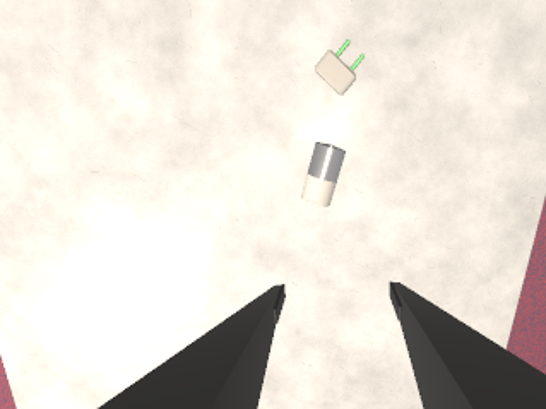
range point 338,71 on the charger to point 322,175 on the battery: 10 cm
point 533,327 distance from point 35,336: 140 cm
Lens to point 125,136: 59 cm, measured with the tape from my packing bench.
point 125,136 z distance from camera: 59 cm
